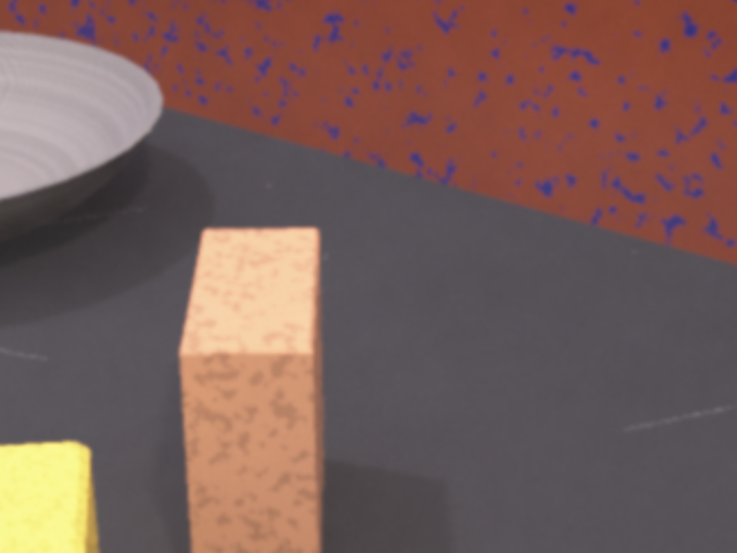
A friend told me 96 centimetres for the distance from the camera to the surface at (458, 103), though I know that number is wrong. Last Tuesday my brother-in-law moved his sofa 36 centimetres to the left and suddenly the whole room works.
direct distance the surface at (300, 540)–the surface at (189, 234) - 21.8 centimetres
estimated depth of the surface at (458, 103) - 79.6 centimetres
